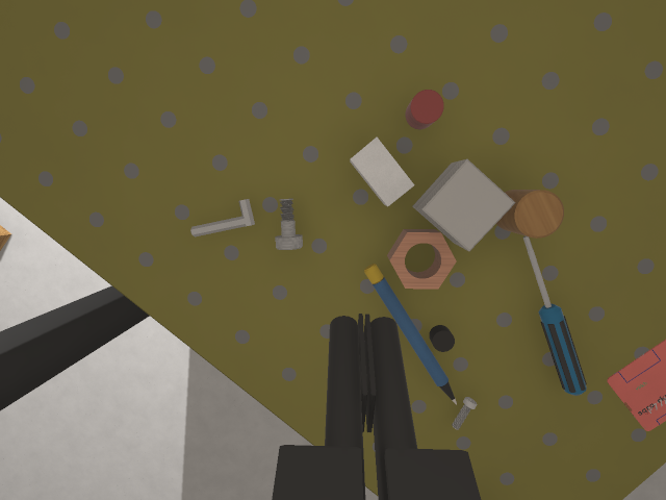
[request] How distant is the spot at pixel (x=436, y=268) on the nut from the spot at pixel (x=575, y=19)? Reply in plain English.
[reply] Straight-line distance, the spot at pixel (x=436, y=268) on the nut to the spot at pixel (x=575, y=19): 0.18 m.
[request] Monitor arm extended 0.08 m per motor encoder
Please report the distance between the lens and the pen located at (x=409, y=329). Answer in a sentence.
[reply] The camera sees the pen located at (x=409, y=329) at a depth of 0.28 m.
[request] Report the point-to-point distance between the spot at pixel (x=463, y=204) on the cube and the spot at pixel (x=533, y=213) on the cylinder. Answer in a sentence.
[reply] Taking depth into account, the spot at pixel (x=463, y=204) on the cube and the spot at pixel (x=533, y=213) on the cylinder are 0.04 m apart.
